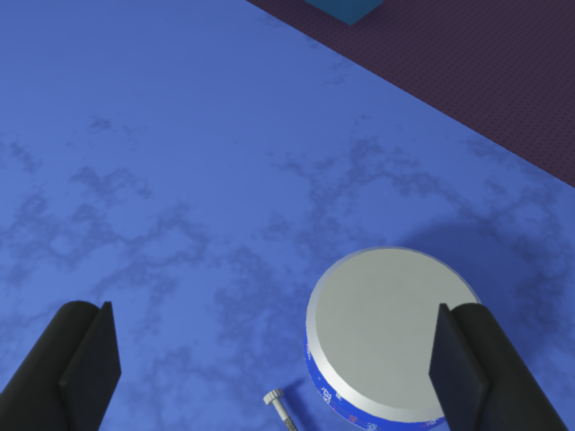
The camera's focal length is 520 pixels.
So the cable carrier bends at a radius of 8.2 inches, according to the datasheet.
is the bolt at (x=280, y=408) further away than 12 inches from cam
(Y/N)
N
